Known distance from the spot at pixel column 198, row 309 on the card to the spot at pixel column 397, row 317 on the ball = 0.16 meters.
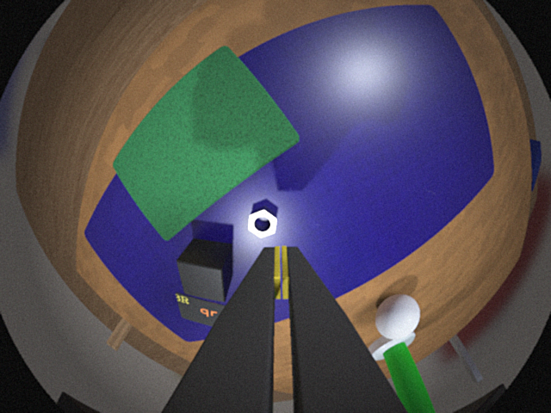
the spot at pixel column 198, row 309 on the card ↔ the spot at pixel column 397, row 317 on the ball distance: 0.16 meters
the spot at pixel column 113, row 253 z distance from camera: 0.116 meters
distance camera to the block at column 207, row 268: 0.083 meters
